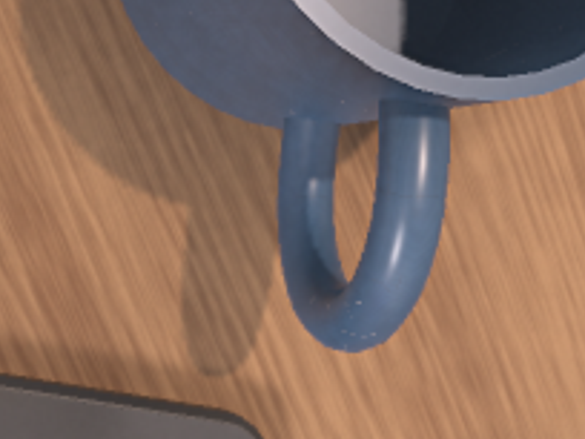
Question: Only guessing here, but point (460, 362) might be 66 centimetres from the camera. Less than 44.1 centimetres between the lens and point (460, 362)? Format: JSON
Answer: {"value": true}

